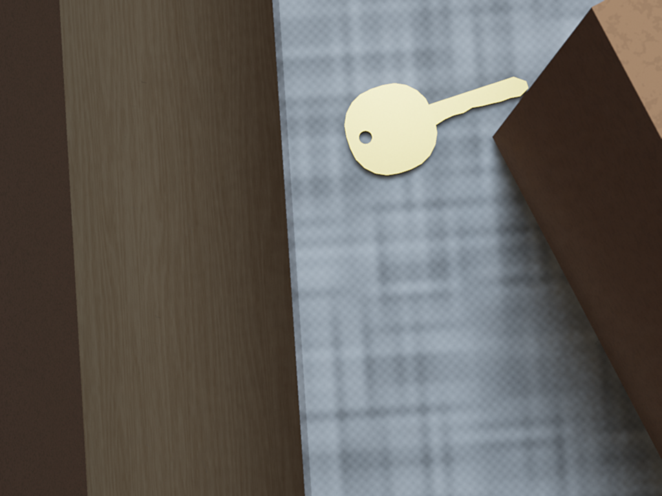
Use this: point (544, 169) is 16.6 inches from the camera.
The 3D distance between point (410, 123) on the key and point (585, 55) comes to 6.6 inches.
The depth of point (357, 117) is 18.8 inches.
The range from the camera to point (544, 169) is 16.6 inches.
